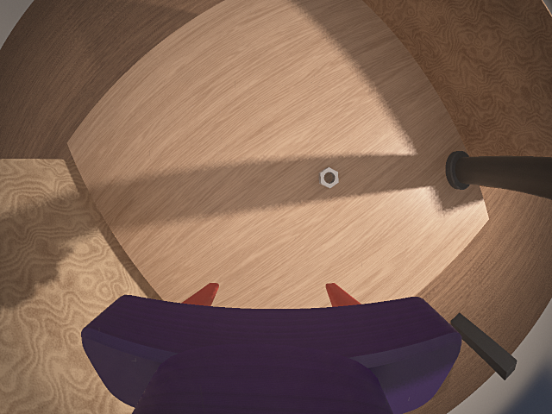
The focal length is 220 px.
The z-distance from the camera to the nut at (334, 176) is 38.8 cm.
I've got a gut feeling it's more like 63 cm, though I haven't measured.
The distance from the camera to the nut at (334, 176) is 38.8 cm.
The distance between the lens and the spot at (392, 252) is 42.4 cm.
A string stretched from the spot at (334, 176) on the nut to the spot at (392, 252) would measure 20.9 cm.
